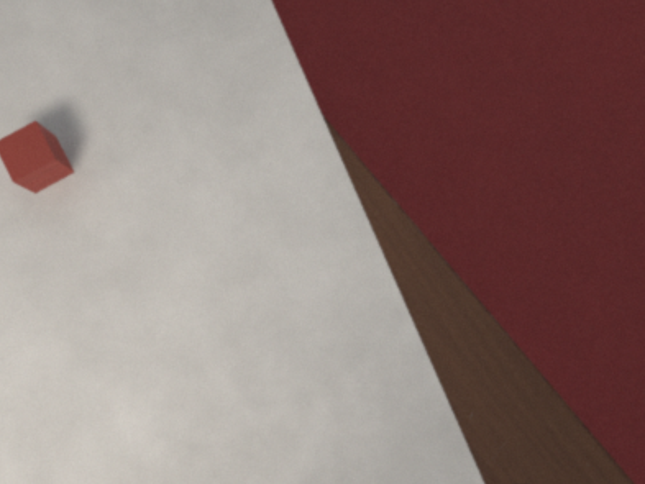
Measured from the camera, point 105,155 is 363mm away.
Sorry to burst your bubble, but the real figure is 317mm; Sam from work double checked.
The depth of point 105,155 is 317mm.
